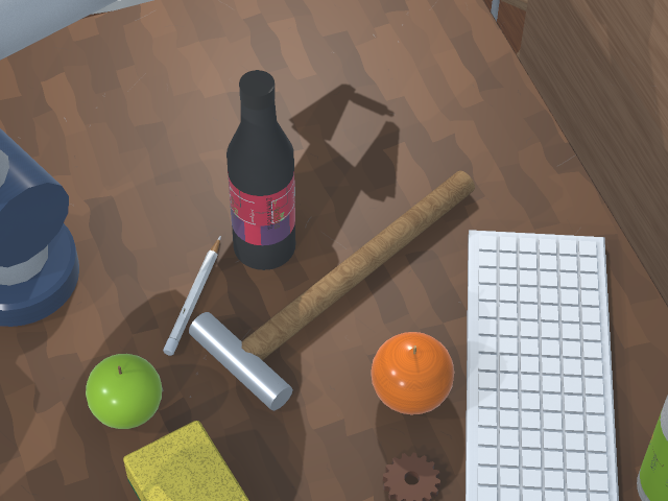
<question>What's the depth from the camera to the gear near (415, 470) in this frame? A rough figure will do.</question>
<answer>approximately 1.3 m</answer>
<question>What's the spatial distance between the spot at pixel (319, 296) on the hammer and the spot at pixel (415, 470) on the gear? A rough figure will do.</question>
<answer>approximately 0.2 m</answer>
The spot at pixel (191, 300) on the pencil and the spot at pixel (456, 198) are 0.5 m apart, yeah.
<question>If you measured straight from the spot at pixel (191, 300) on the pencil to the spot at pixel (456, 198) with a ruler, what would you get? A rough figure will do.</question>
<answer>0.5 m</answer>
